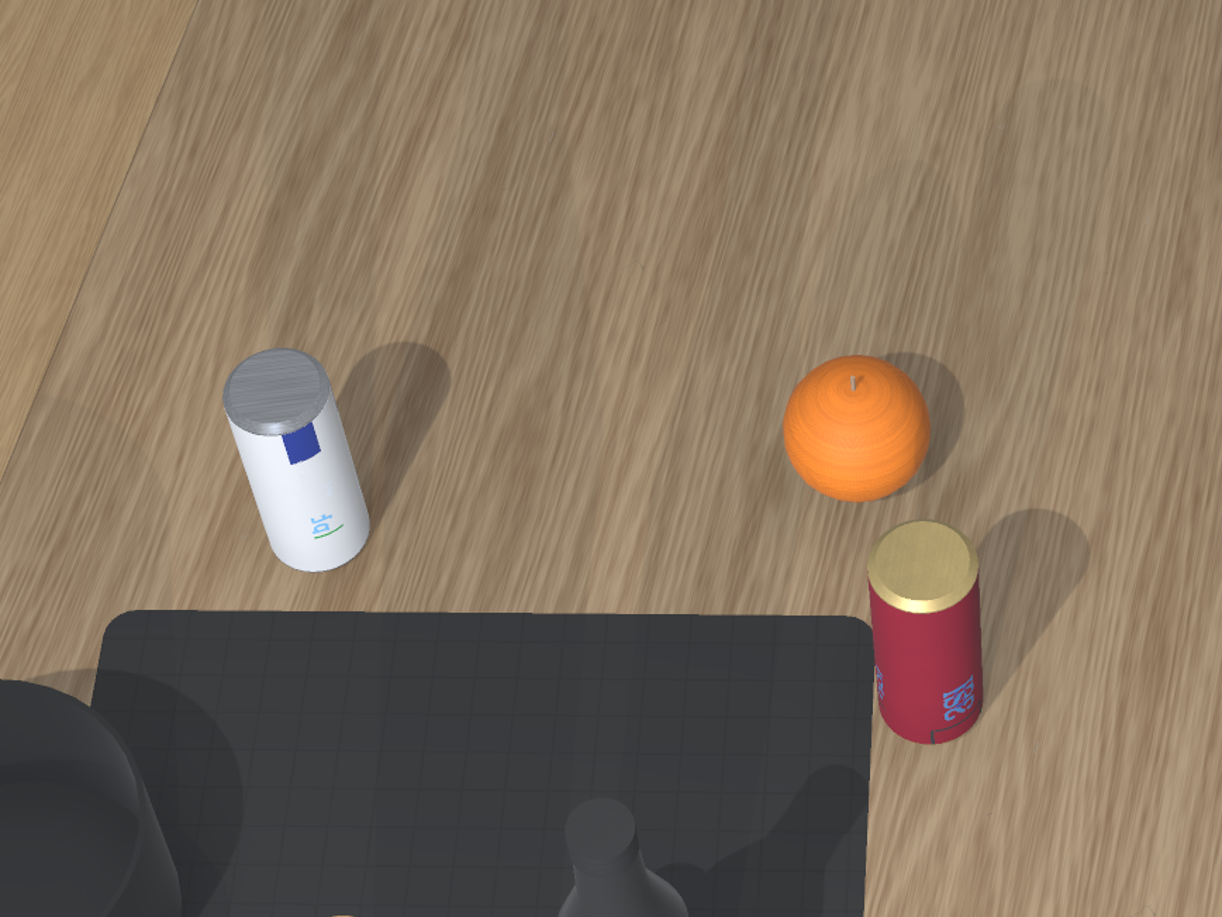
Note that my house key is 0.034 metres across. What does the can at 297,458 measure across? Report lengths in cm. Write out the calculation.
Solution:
Distance from the camera ≈ 180.3 cm
Endpoints: (248, 476), (346, 443)
Apparent size = √((346 - 248)² + (476 - 443)²) = 103 px
Focal length ≈ 3590 px
Real size = distance from the camera × apparent size / focal length = 180.3 × 103 / 3590 = 5.2 cm
